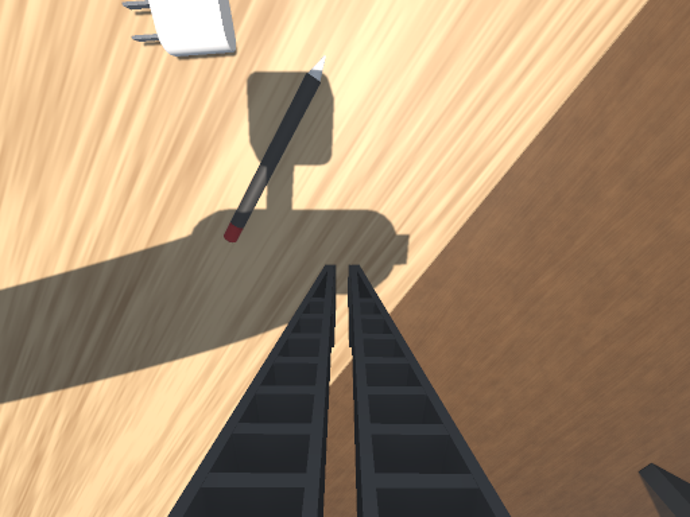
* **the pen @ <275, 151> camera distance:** 18.3 centimeters
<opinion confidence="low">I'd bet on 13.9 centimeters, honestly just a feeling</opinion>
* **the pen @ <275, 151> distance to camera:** 18.3 centimeters
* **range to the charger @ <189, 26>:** 14.7 centimeters
